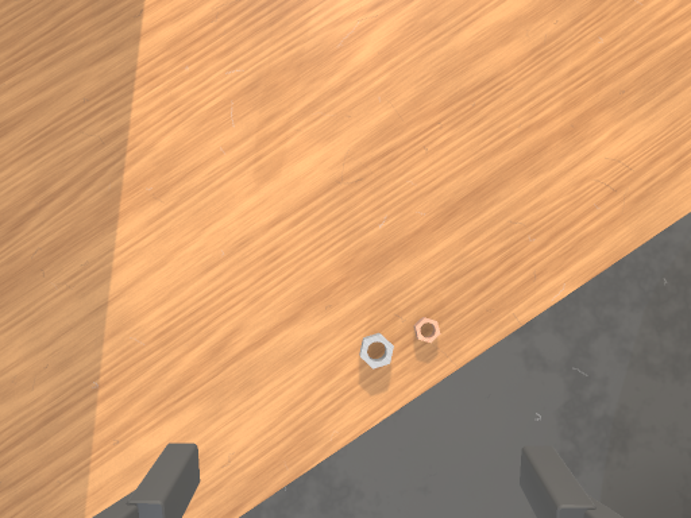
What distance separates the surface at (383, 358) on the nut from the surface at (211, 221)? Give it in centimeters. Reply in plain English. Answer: Roughly 9.4 centimetres in a straight line.
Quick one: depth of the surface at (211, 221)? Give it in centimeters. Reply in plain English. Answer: Estimated at 20.9 centimetres.
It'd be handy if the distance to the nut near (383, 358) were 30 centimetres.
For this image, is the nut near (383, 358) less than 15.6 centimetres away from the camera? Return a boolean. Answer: false
